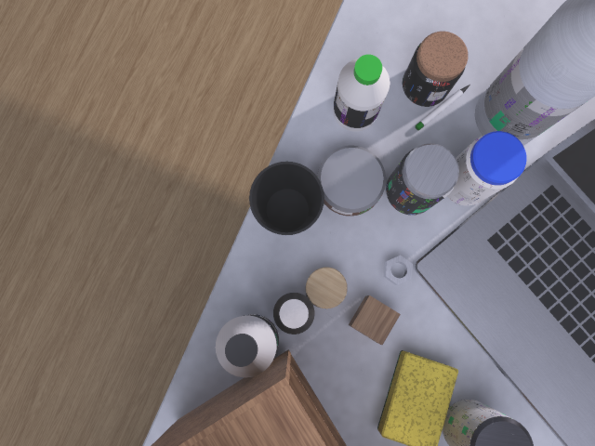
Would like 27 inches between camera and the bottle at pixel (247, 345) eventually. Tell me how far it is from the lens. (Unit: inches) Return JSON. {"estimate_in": 21.8}
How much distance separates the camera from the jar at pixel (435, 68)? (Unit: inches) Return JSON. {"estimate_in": 26.9}
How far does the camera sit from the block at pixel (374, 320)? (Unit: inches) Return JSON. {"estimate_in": 27.5}
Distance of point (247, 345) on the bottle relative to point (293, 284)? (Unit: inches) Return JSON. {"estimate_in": 7.9}
